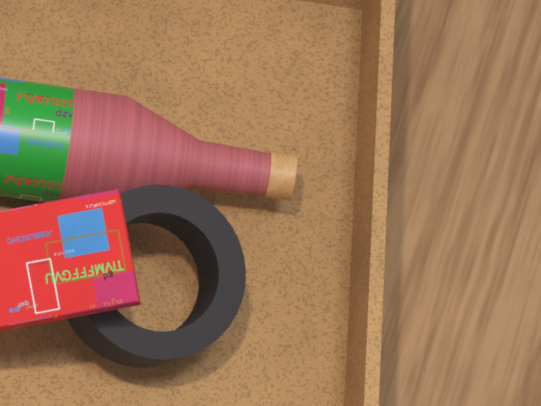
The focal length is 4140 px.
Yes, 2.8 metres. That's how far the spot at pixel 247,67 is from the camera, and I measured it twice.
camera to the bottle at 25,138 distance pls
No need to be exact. Approx. 2.7 metres
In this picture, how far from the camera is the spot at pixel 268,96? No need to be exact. Approx. 2.8 metres
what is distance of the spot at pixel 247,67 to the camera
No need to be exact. 2.8 metres
